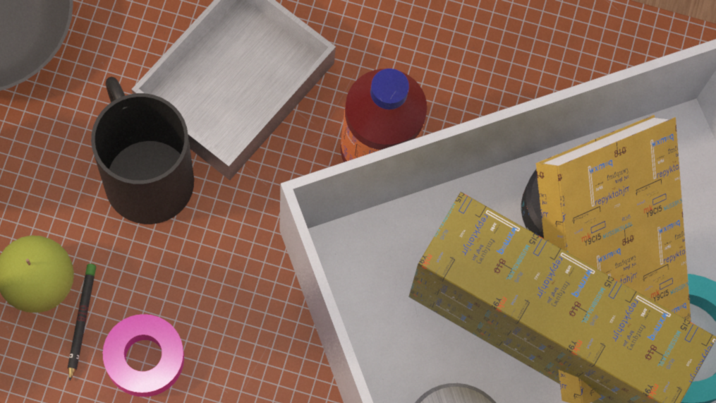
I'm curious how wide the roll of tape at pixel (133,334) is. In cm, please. 7 centimeters wide.
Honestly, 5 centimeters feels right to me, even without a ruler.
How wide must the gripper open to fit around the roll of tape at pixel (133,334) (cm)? Roughly 7 centimeters.
